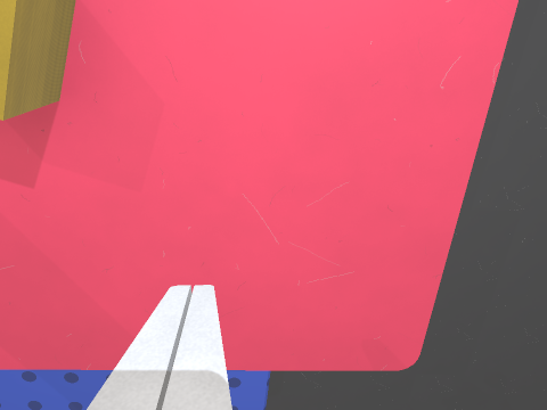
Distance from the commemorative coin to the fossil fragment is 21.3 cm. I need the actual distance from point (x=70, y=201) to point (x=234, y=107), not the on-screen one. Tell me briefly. Around 11.4 cm, point to point.
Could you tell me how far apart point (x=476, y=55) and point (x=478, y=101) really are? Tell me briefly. Approximately 2.6 cm.
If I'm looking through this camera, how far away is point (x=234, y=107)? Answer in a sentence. It's 21.5 cm away.
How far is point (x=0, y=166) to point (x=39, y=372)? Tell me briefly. Estimated: 16.2 cm.
